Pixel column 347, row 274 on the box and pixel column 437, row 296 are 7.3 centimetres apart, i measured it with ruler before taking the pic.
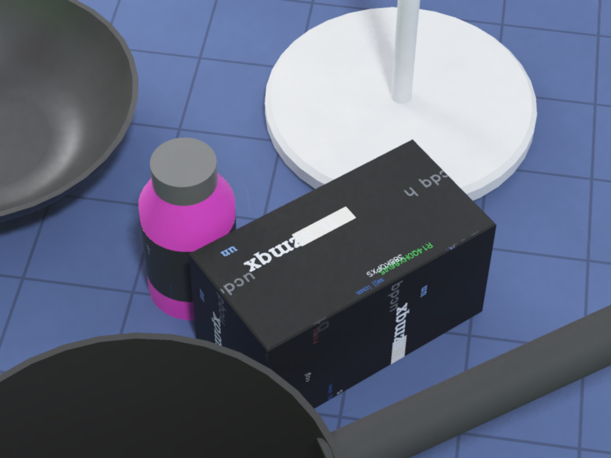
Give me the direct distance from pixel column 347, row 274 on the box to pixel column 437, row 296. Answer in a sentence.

I get 7.3 centimetres.

